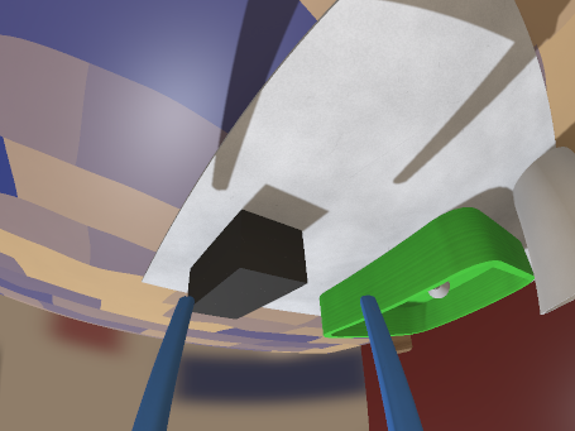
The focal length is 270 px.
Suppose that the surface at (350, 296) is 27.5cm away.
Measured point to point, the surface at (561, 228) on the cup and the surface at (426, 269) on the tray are 11.6cm apart.
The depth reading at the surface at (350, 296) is 27.5cm.
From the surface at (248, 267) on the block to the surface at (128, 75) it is 12.2cm.
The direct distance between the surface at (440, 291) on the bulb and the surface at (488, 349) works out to 67.6cm.
